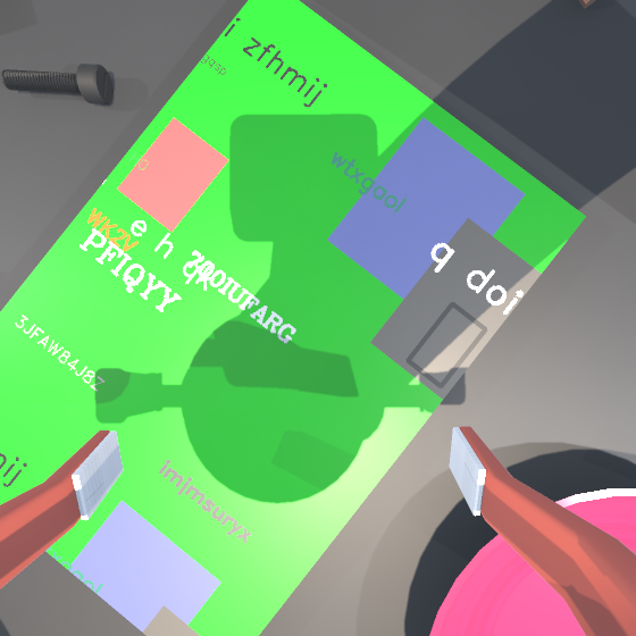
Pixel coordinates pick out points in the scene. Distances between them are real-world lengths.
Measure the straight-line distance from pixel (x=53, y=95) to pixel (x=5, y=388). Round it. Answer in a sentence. It comes to 13 cm.
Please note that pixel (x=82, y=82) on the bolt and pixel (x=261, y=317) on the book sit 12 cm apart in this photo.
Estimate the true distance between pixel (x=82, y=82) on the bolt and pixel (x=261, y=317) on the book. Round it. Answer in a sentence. It's 12 cm, as stated.
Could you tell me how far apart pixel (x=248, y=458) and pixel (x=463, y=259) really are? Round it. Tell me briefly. 11 cm
